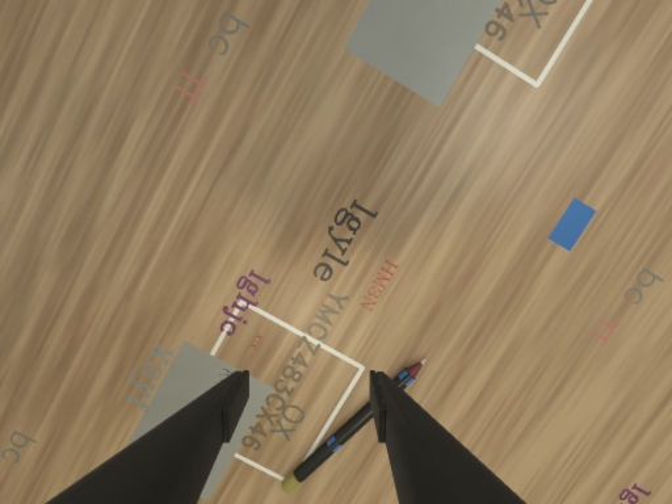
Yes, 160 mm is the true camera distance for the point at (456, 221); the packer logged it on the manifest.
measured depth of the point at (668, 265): 163 mm.
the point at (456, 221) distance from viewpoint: 160 mm.
